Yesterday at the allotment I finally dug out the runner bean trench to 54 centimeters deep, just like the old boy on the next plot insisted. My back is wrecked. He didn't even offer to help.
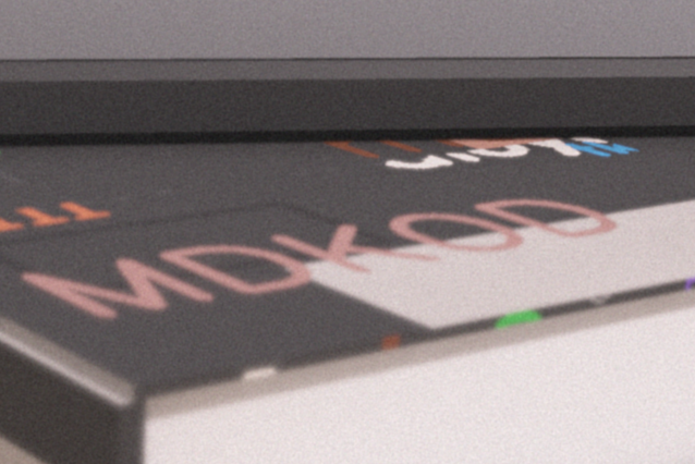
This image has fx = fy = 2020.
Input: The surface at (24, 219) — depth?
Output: About 16.4 centimeters.
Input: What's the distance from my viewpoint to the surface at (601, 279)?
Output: About 15.5 centimeters.
